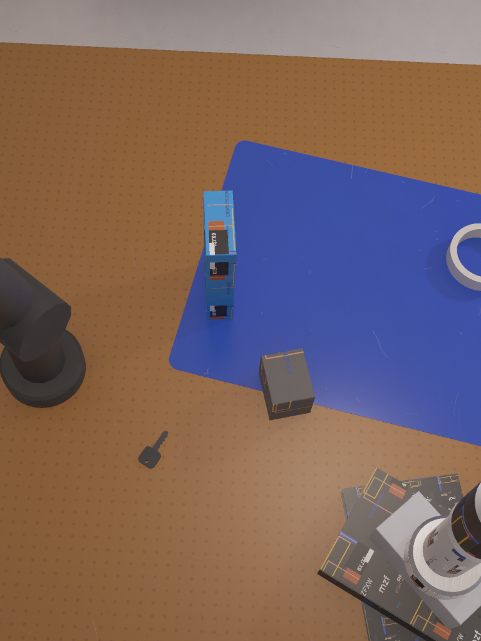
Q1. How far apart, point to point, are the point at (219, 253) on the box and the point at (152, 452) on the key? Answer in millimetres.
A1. 272 millimeters.

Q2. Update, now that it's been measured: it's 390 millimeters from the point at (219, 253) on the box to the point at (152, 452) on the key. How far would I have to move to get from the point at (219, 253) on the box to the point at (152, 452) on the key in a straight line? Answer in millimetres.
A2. 390 millimeters.

